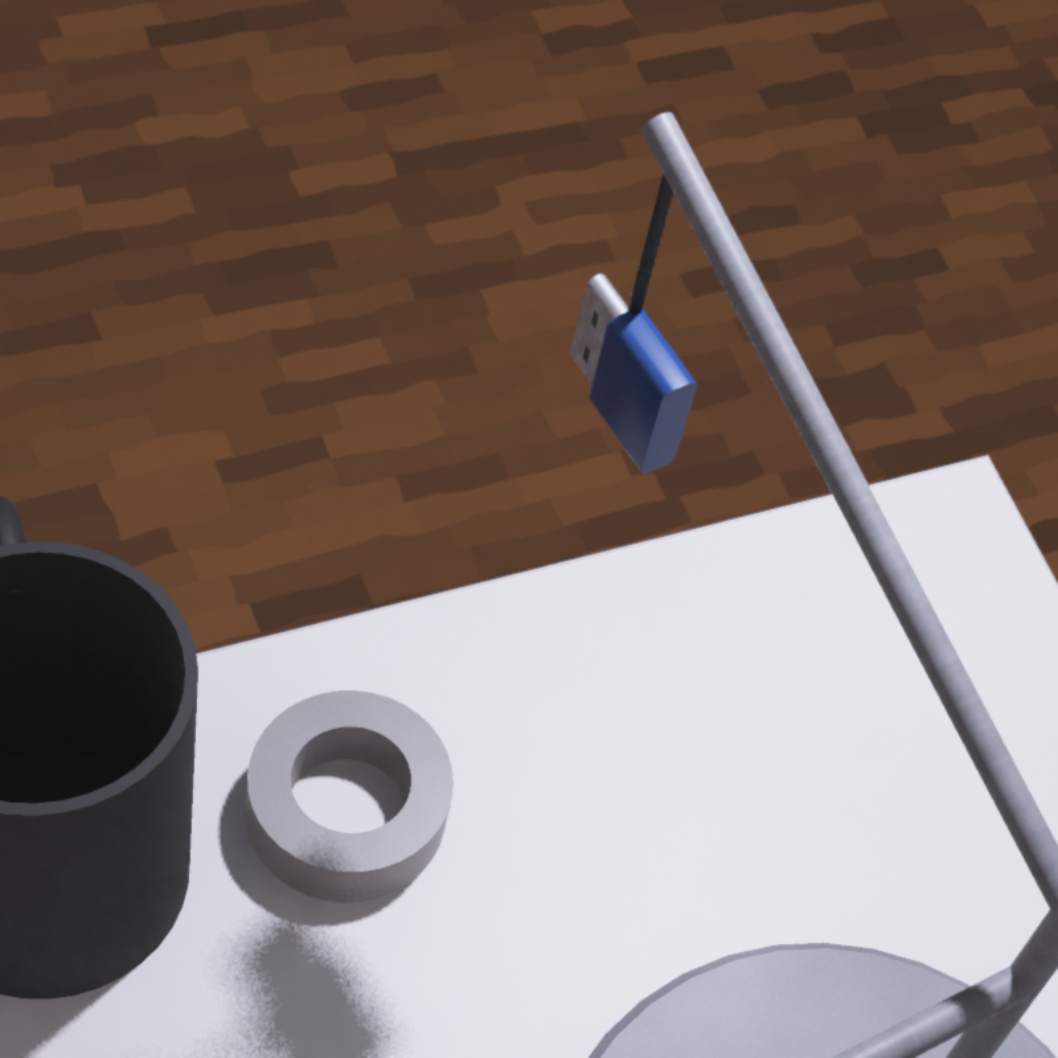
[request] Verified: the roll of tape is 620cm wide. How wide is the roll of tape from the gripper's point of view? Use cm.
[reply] 620cm can't be right. It looks like about 5.3cm.
